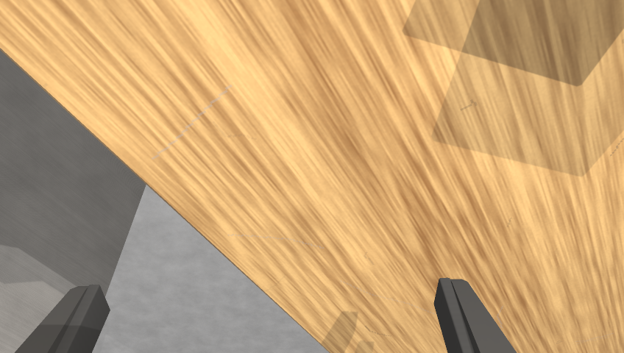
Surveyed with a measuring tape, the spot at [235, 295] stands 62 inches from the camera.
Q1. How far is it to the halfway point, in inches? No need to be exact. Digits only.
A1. 31

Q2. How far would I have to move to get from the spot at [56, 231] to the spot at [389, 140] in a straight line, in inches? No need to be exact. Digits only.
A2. 21

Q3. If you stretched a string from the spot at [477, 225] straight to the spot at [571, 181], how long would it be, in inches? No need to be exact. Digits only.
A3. 1

